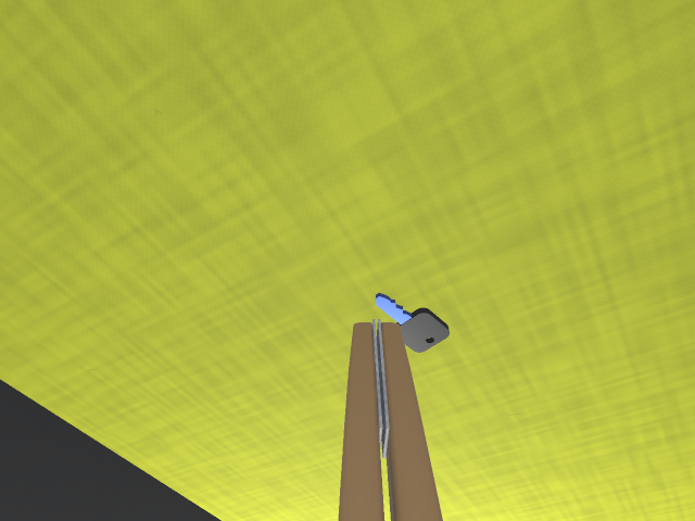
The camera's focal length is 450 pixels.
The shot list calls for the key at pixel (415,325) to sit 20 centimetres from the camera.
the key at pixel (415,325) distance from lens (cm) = 20.6
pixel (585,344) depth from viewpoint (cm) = 21.5
